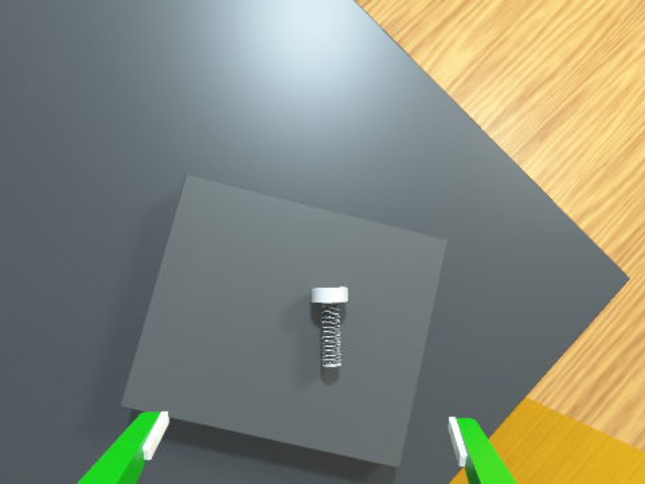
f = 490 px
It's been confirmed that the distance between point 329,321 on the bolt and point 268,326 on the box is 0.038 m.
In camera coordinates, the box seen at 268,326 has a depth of 0.287 m.
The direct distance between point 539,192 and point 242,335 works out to 0.219 m.
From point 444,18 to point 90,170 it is 1.002 m.
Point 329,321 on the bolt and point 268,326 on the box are 0.038 m apart.
